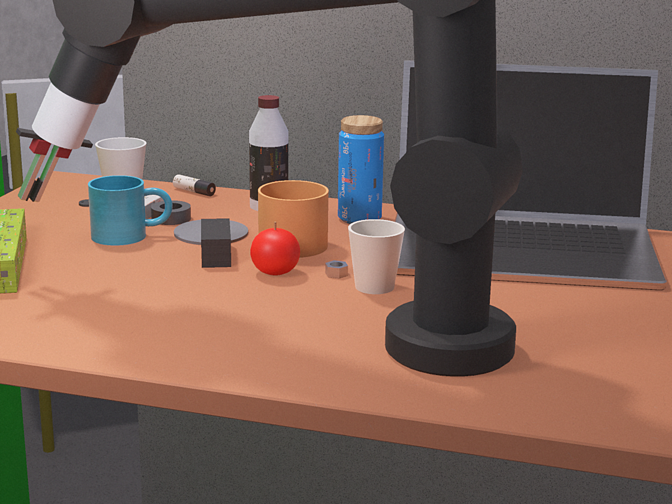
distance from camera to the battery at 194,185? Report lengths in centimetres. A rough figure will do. Approx. 178 centimetres.
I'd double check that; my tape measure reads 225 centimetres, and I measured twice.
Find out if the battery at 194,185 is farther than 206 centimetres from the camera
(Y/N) Y.
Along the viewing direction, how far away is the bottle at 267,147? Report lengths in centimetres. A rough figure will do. Approx. 212 centimetres.
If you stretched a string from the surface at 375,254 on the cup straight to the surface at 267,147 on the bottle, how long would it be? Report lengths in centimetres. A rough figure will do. Approx. 45 centimetres.
